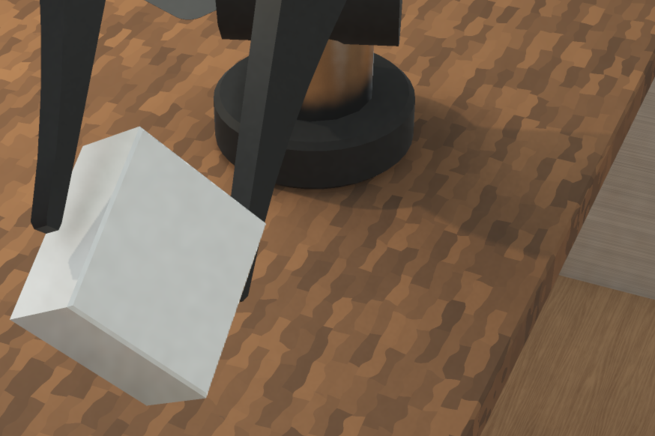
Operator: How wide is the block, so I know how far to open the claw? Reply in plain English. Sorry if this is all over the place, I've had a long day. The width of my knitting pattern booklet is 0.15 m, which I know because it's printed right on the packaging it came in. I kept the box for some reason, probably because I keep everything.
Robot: Probably around 0.049 m.
